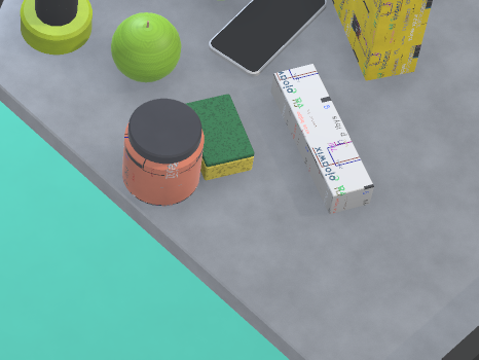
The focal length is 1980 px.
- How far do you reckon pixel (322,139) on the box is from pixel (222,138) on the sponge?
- 0.11 metres
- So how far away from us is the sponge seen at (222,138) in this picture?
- 2.21 metres
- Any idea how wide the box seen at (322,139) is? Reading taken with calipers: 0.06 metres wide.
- 0.06 metres
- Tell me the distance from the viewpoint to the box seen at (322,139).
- 2.36 metres
